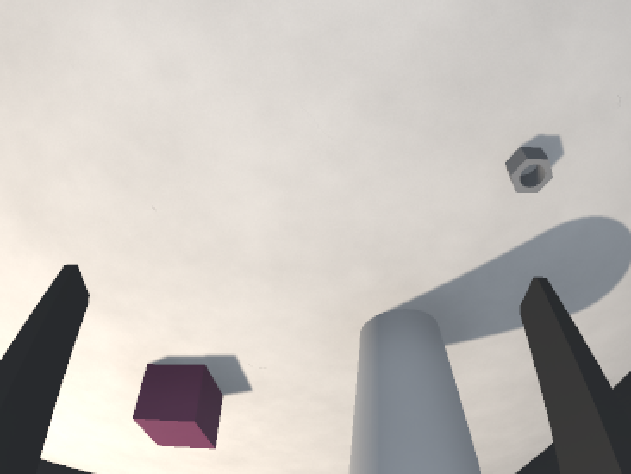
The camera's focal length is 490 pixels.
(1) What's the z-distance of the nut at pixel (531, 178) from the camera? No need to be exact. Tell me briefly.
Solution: The depth is 22cm.
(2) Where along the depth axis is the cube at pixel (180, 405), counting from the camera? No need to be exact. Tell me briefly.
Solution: Close to 31cm.
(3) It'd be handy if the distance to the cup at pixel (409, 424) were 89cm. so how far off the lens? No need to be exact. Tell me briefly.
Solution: Approximately 23cm.
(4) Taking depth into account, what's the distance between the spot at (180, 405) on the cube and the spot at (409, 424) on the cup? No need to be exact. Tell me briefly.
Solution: 16cm or so.
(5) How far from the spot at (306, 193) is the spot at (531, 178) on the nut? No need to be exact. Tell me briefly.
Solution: Roughly 11cm in a straight line.
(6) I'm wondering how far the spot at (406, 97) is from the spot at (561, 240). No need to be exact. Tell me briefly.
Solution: Estimated: 13cm.
